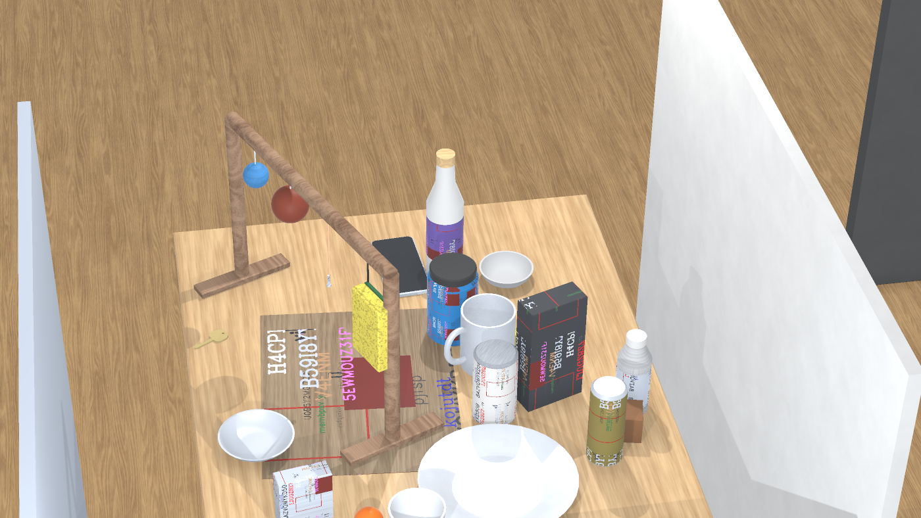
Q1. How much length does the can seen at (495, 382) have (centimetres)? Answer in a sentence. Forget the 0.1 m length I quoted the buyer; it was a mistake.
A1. Along its longest axis, the can seen at (495, 382) measures 13 cm.

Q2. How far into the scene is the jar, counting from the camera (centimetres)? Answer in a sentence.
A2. Relative to the camera, the jar sits at a depth of 306 cm.

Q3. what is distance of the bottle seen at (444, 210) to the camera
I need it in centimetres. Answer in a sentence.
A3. Seen from the camera, the bottle seen at (444, 210) lies at a depth of 317 cm.

